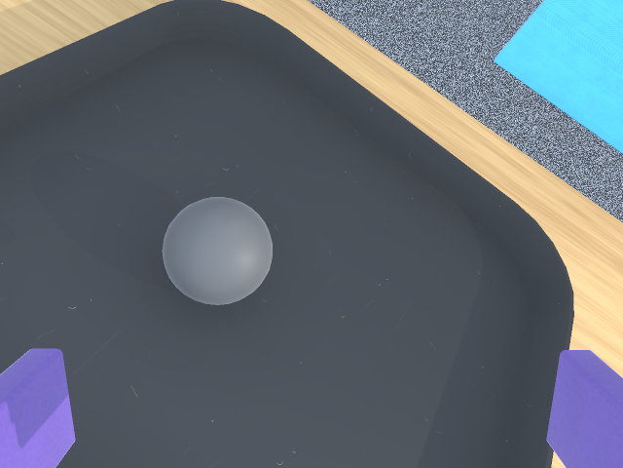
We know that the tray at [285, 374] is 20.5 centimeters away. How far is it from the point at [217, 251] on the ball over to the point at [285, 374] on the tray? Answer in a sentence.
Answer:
It comes to 6.8 centimeters.
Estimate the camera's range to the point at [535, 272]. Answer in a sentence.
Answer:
That's 29.3 centimeters.
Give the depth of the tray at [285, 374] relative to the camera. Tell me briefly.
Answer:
20.5 centimeters.
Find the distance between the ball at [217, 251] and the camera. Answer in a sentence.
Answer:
The depth is 17.5 centimeters.
